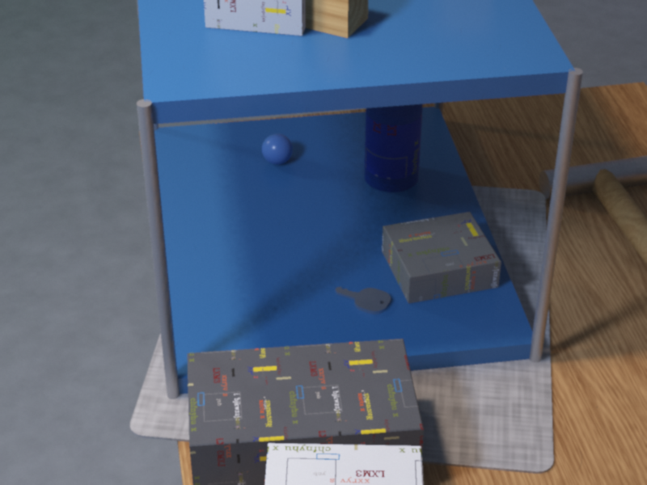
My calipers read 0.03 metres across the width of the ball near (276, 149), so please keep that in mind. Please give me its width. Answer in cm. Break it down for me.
Actual size = 3.0 cm (from the question)
There's nothing to calculate: the width is 3.0 cm.
